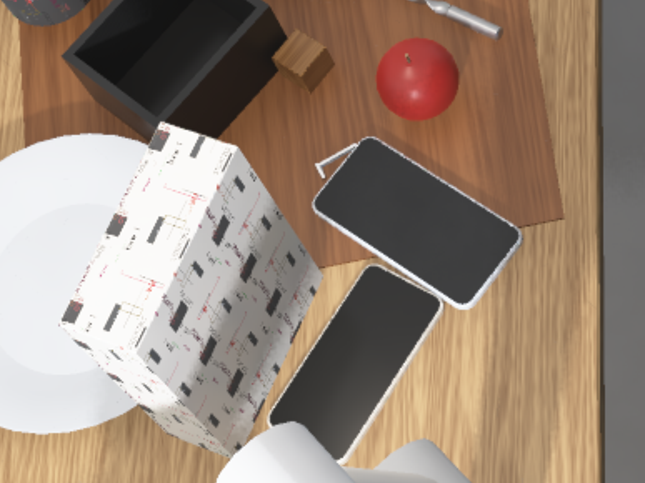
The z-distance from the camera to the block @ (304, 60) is 171 cm.
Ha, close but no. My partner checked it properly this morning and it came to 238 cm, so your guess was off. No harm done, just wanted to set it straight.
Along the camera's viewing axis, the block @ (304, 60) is 238 cm out.
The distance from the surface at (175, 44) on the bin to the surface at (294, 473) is 91 cm.
